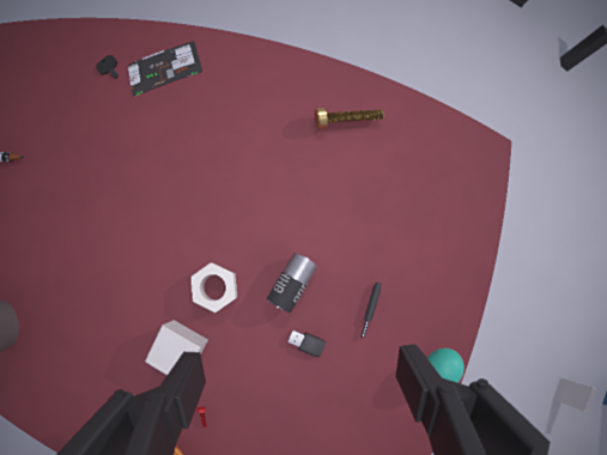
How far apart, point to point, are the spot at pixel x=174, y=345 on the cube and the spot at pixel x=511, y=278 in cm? Roughly 144.5 cm.
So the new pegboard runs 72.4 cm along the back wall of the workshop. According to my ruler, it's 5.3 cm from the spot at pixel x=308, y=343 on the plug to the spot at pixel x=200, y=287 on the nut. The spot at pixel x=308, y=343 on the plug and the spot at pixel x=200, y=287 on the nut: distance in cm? 5.3 cm.
